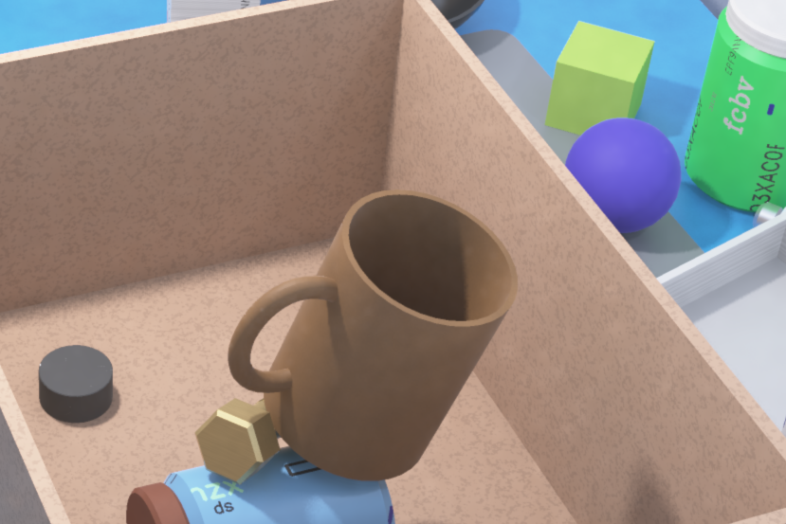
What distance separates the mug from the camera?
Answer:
The mug has a depth from the camera of 0.881 m.
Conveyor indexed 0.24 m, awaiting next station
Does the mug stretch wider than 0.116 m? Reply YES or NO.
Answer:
NO.
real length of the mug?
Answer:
Along its longest axis, the mug measures 0.13 m.
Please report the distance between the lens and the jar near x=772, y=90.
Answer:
Seen from the camera, the jar near x=772, y=90 lies at a depth of 1.173 m.
